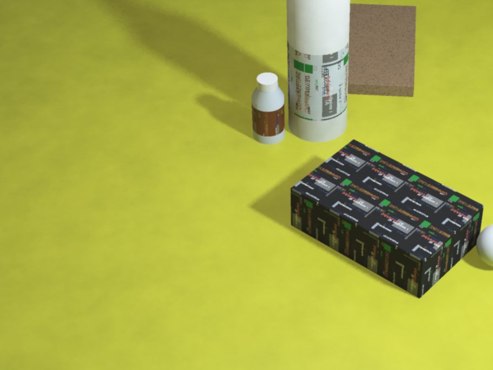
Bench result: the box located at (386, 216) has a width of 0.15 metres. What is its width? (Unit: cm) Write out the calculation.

Real span ≈ 15.0 cm, as given
There's nothing to calculate: the width is 15.0 cm.
